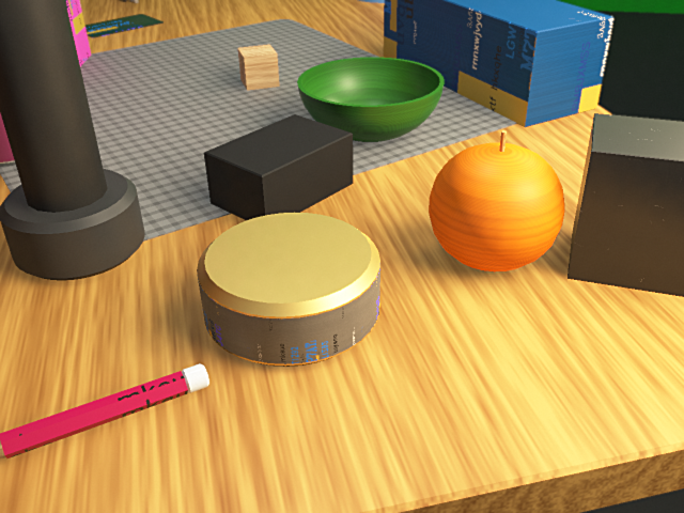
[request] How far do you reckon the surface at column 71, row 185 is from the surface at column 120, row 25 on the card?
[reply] Somewhere around 19.8 in.
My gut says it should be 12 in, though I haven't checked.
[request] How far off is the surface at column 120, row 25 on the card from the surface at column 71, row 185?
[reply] I get 19.8 in.
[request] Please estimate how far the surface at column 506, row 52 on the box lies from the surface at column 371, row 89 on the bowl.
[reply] That's roughly 4.2 in.
